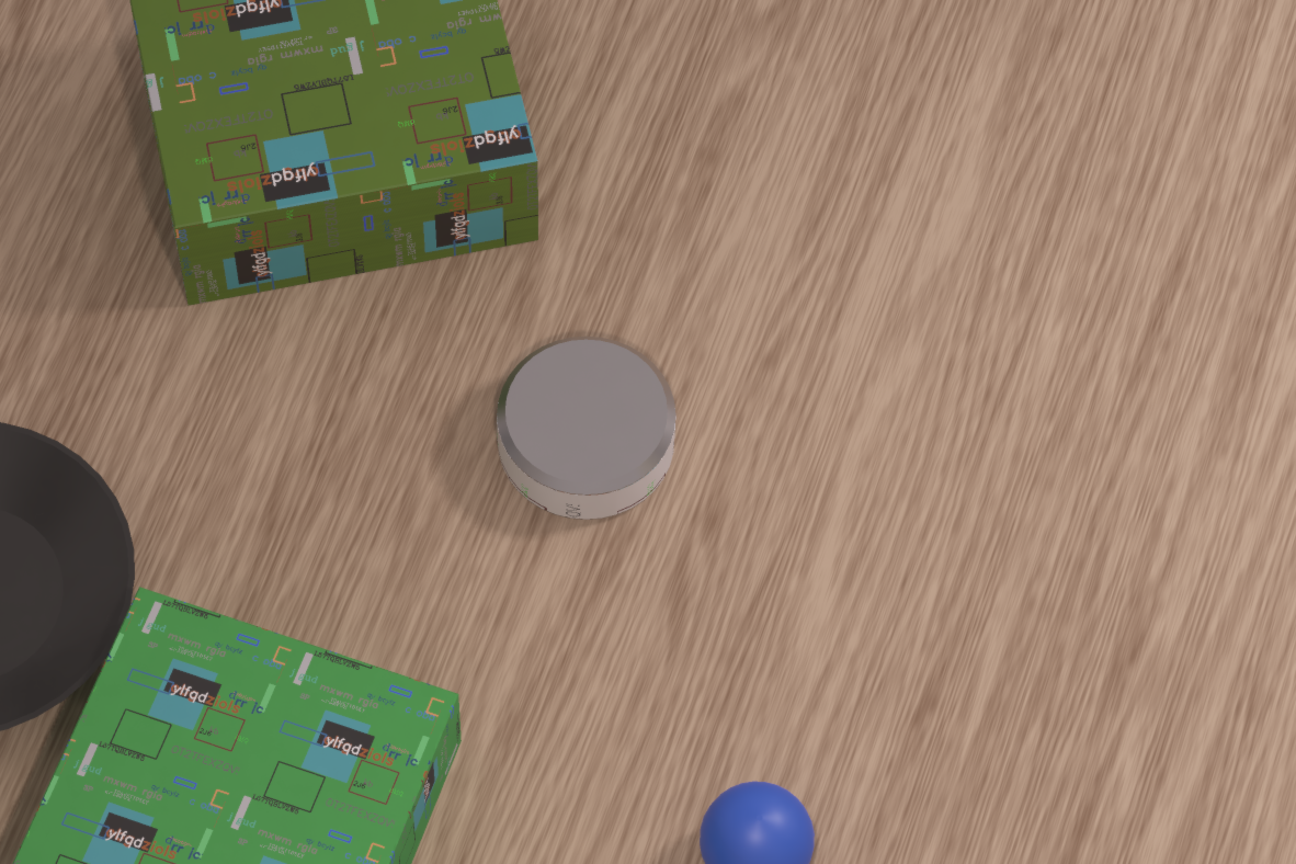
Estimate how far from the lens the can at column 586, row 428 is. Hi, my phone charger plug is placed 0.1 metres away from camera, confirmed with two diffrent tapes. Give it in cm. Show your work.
Actual size ≈ 8.4 cm
Edge pixels: (497, 428), (674, 428)
Apparent size = 674 - 497 = 177 px
Focal length ≈ 3740 px
Depth = focal length · actual size / apparent size = 3740 · 8.4 / 177 = 177.5 cm
